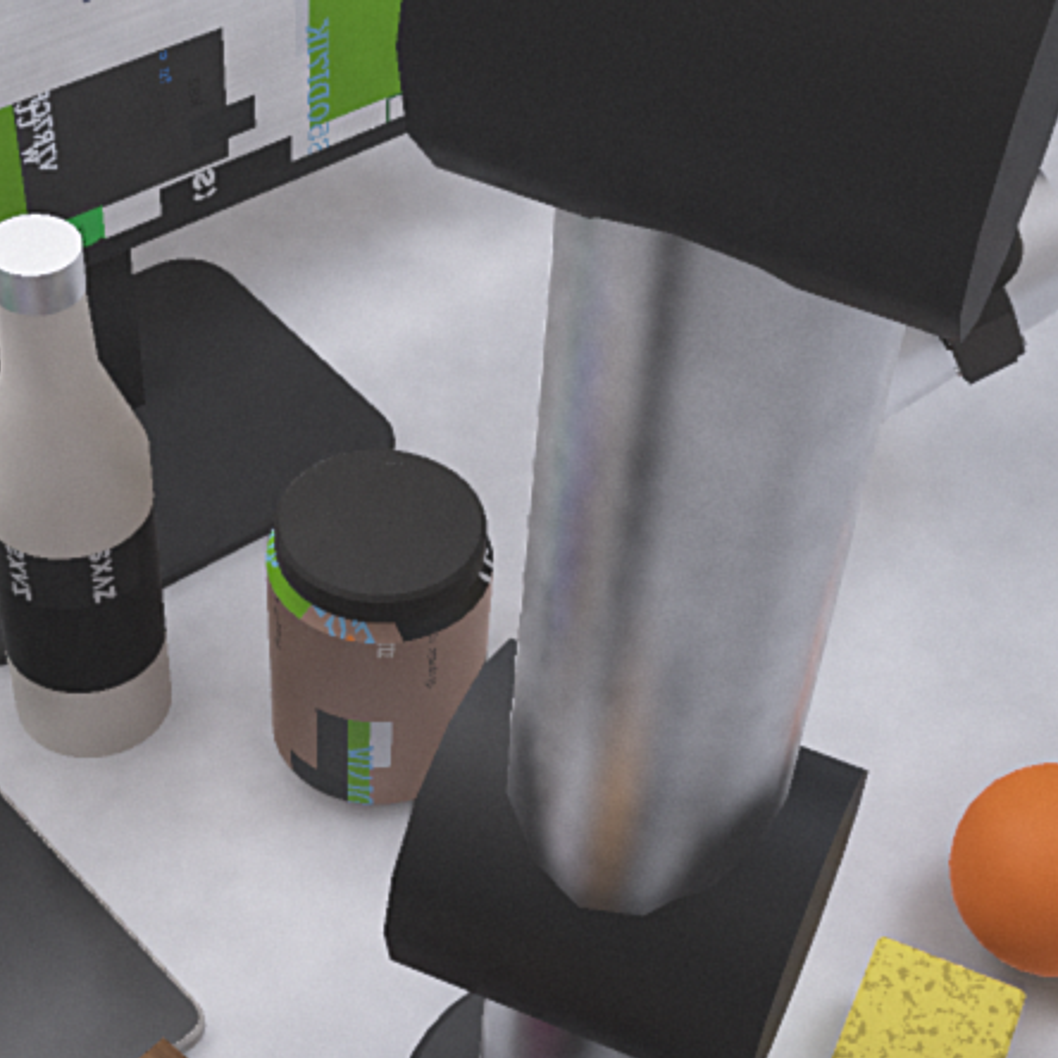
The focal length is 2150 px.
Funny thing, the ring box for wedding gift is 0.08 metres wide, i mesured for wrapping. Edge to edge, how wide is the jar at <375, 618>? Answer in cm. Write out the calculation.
Depth ≈ 78.3 cm
Edge pixels: (270, 626), (487, 626)
Apparent size = 487 − 270 = 217 px
True size = depth × apparent size ÷ focal length = 78.3 × 217 ÷ 2150 = 7.9 cm
